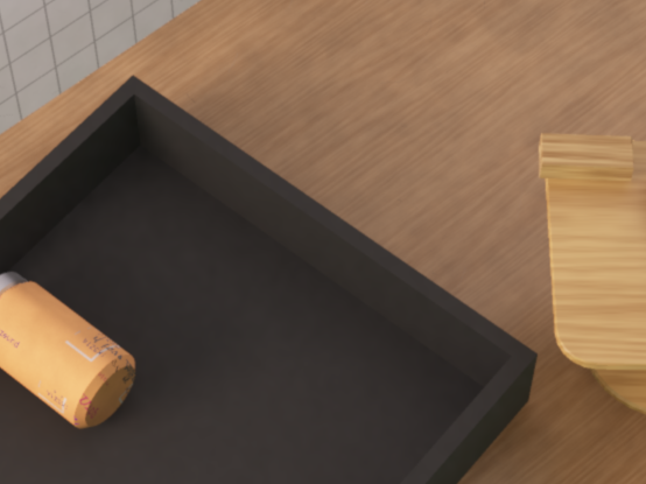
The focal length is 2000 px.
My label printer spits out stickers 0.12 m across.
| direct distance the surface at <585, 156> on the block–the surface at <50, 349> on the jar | 0.42 m |
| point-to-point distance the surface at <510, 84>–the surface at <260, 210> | 0.26 m |
